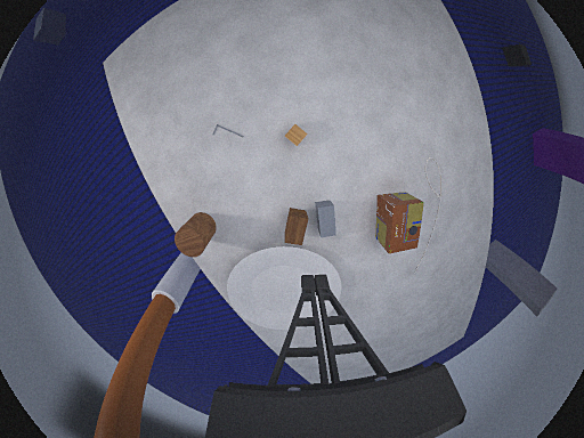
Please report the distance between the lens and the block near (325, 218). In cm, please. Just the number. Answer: 36.2
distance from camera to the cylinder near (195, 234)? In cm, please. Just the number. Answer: 31.8
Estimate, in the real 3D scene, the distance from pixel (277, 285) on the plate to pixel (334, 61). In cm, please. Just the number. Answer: 48
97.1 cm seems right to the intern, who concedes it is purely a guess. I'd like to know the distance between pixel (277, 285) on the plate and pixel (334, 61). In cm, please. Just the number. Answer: 48
